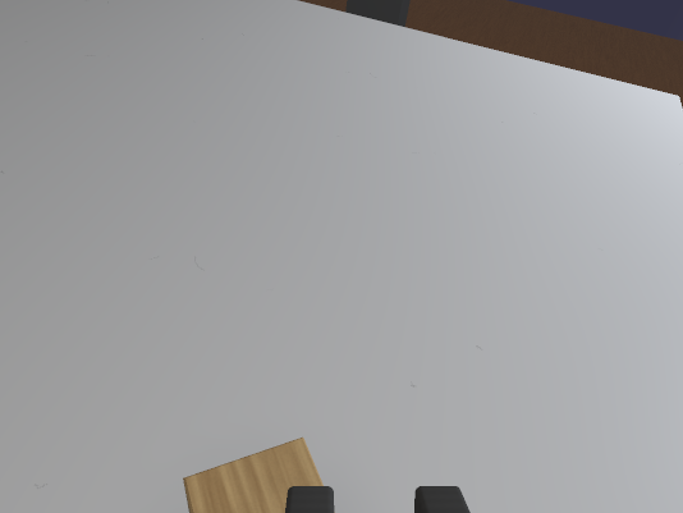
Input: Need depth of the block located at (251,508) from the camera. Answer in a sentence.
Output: It's 0.168 meters away.
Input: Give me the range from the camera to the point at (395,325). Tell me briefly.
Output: Depth: 0.292 meters.
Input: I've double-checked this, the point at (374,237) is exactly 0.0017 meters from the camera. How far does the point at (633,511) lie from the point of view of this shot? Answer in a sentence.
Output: It's 0.228 meters away.
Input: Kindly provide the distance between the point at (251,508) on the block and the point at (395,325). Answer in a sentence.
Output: The distance is about 0.144 meters.
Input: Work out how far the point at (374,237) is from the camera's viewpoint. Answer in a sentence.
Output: It looks closer to 0.348 meters, so I'd double-check that 0.0017 meters.
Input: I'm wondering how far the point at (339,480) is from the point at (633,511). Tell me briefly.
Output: Around 0.13 meters.
